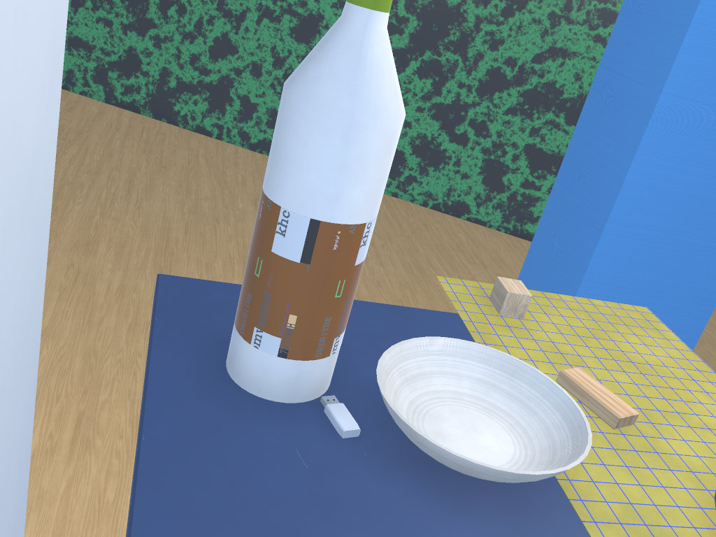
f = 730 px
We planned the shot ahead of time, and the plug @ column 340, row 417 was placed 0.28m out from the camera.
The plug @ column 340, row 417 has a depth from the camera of 0.28m.
